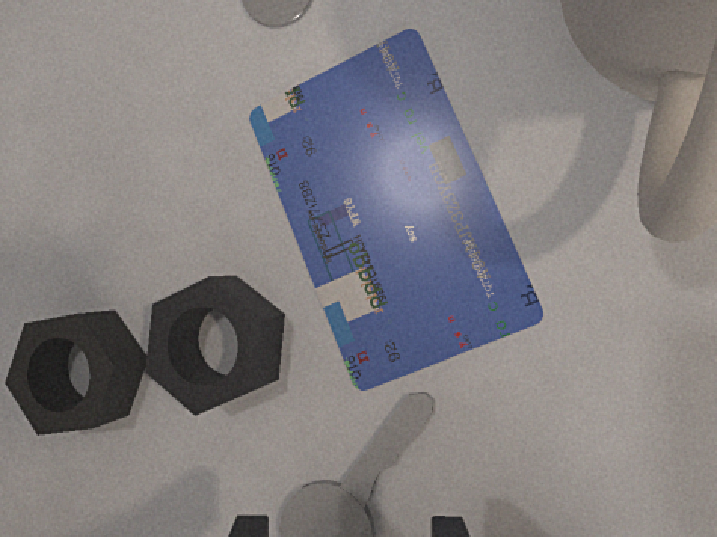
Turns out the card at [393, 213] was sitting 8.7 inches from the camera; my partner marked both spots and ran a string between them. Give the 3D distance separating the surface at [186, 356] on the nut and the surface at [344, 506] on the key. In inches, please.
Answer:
2.9 inches
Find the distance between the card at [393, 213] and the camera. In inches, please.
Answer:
8.7 inches
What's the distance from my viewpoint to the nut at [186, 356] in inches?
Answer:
9.1 inches
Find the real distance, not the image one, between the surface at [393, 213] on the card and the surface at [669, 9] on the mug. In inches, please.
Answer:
4.2 inches
